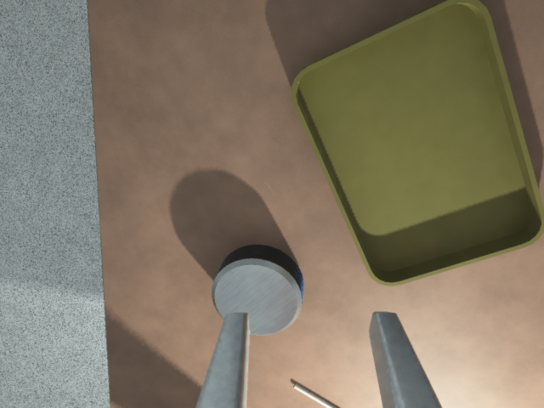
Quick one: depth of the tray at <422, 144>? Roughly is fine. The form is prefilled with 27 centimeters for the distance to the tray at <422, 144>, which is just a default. ~36 centimeters
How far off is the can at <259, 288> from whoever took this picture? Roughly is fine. ~39 centimeters
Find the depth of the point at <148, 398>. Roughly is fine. ~52 centimeters
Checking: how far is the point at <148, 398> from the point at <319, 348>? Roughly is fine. ~22 centimeters
